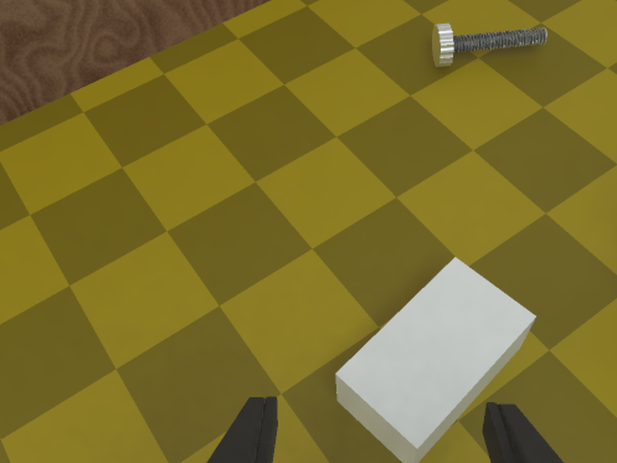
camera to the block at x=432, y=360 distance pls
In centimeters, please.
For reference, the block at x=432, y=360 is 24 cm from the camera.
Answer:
24 cm
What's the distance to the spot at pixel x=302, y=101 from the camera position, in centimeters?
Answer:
approx. 36.7 cm
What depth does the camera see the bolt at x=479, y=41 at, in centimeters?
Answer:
approx. 36.5 cm
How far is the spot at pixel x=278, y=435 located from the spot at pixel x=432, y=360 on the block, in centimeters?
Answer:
approx. 7.1 cm
